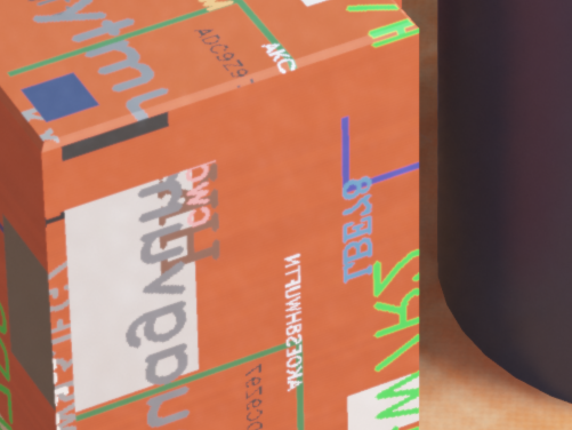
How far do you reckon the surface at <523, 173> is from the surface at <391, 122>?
0.211 metres
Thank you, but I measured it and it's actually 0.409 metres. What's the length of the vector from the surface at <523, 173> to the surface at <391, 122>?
0.409 metres
